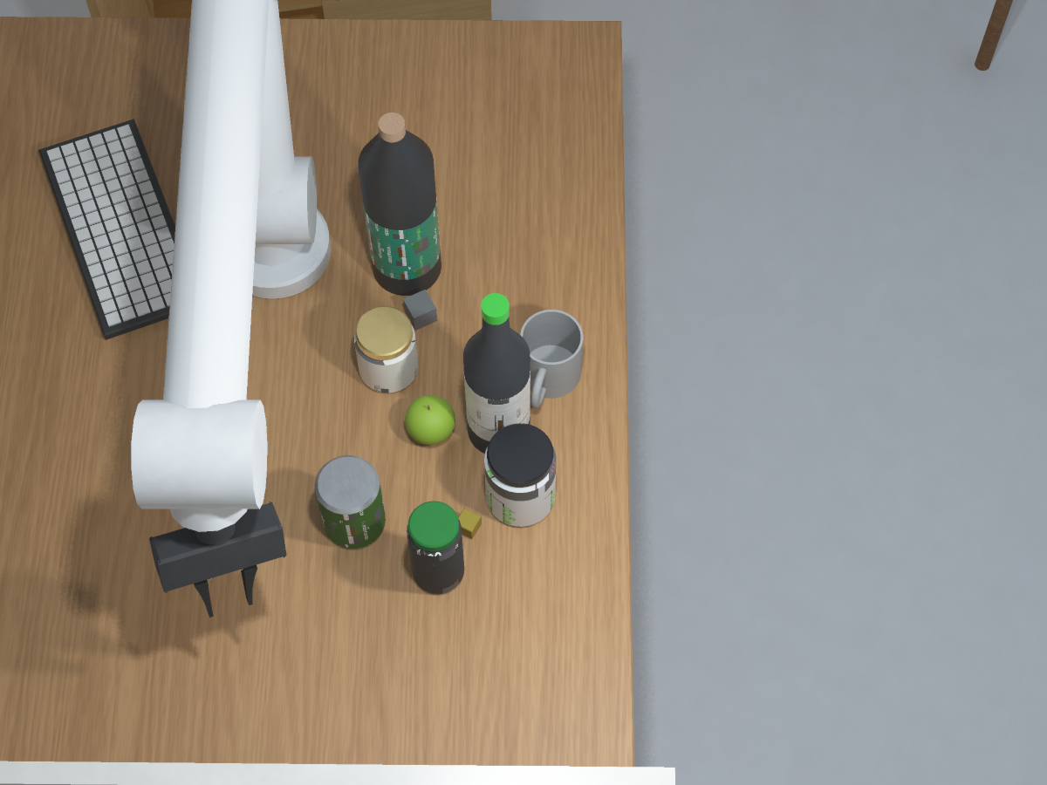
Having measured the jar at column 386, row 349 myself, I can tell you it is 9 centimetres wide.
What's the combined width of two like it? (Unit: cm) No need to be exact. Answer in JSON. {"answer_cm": 18}
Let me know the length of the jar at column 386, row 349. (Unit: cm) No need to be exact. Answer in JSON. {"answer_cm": 14}
